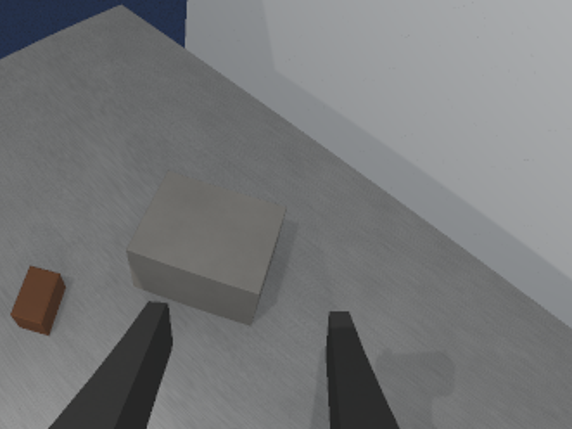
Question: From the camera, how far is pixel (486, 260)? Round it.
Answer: About 76 cm.

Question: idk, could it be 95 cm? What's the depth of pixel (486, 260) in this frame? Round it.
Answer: About 76 cm.

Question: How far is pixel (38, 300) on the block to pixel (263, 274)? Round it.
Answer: About 21 cm.

